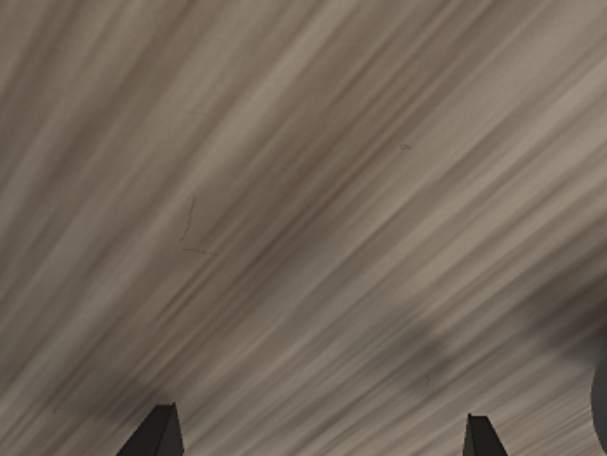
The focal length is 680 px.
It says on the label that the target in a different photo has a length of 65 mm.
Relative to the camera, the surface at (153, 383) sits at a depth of 142 mm.
